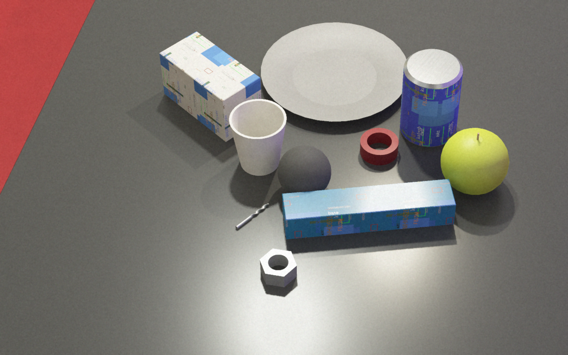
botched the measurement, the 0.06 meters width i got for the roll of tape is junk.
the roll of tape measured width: 0.05 meters
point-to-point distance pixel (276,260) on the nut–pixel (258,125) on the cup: 0.2 meters
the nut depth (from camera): 1.46 meters
